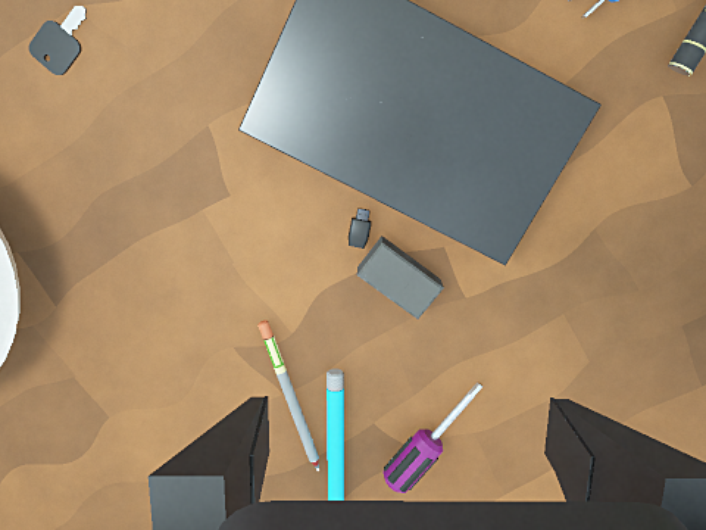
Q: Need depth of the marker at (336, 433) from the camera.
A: 42.8 centimeters
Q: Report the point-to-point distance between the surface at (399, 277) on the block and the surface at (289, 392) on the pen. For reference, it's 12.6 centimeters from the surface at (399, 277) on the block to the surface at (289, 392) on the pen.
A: 12.6 centimeters
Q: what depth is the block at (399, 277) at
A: 41.5 centimeters
